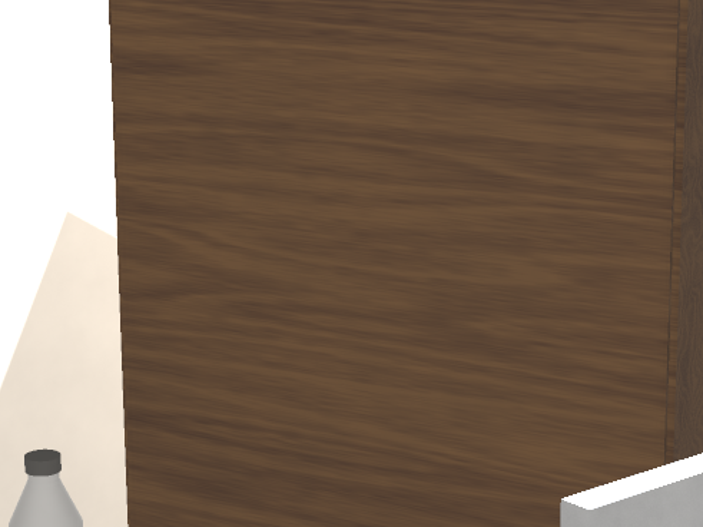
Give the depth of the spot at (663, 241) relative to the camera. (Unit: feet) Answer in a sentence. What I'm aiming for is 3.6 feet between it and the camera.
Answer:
Along the camera's viewing axis, the spot at (663, 241) is 4.3 feet out.
